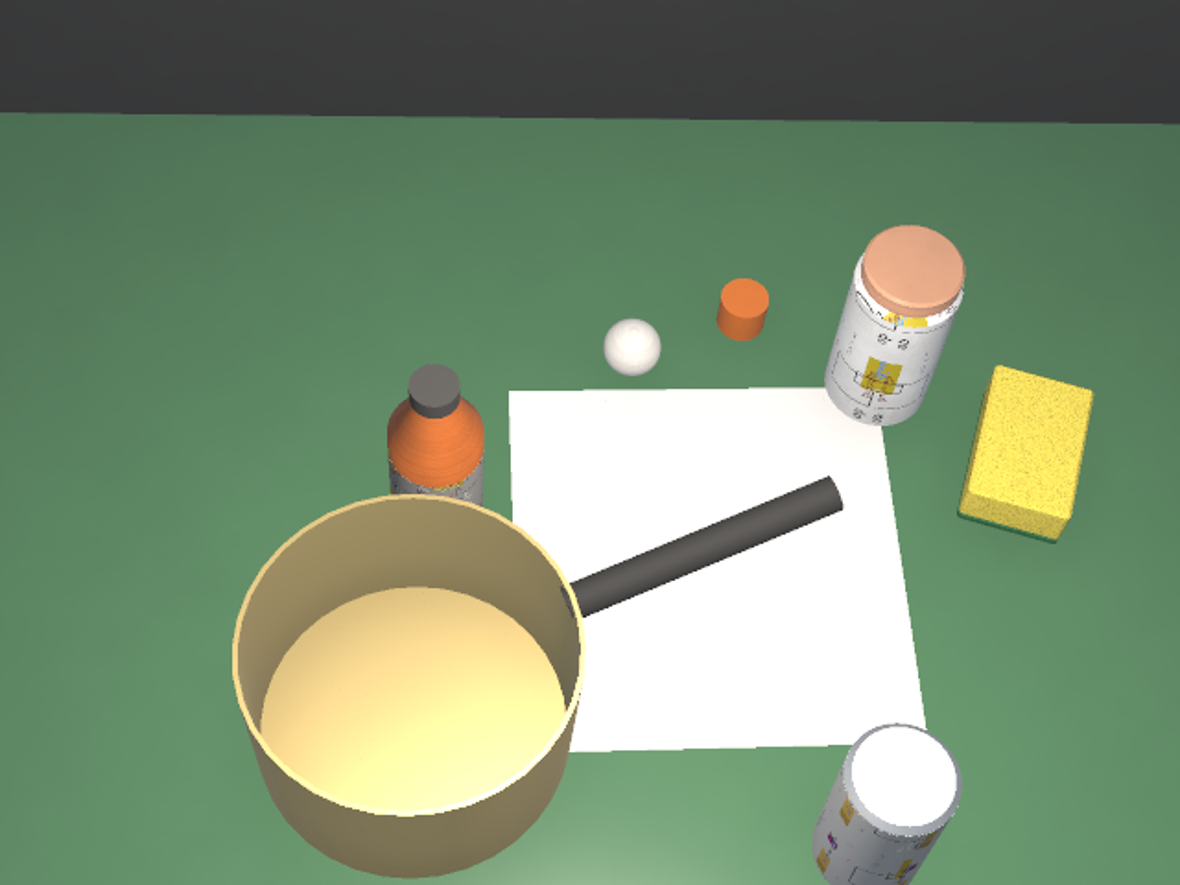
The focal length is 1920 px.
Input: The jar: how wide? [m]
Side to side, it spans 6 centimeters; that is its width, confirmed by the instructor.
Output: 0.06
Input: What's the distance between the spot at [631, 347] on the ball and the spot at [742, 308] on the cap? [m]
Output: 0.079
